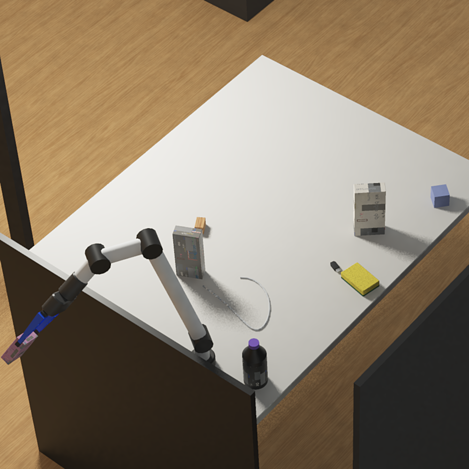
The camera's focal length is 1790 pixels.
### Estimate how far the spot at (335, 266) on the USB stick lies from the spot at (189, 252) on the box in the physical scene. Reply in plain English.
About 44cm.

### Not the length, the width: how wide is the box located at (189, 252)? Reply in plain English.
I'd estimate 9cm.

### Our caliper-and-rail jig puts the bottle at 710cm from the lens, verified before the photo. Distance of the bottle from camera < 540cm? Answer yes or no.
No

